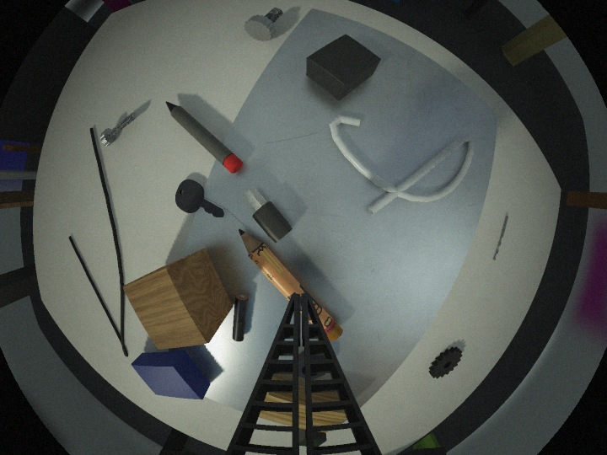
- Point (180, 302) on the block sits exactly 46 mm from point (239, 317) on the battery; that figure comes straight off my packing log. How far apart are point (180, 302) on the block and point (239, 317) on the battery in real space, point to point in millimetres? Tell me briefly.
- 46 mm
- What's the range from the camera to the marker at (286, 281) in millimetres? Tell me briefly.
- Depth: 108 mm.
